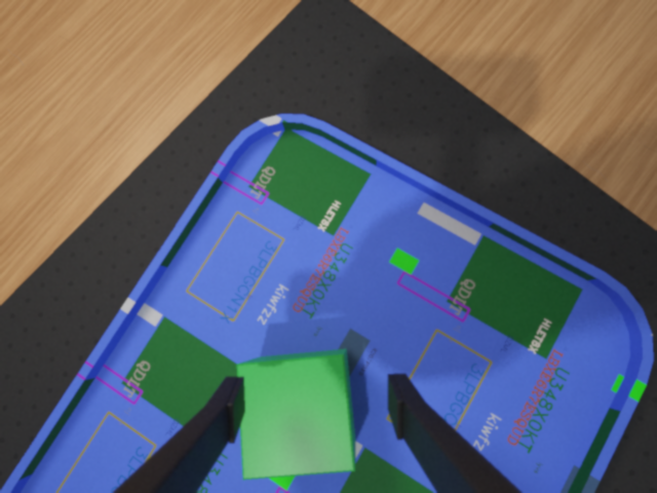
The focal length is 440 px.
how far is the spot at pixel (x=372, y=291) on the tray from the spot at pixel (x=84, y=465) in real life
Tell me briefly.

Roughly 169mm.

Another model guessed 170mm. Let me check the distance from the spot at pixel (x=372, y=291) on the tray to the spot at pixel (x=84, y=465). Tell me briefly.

Roughly 169mm in a straight line.

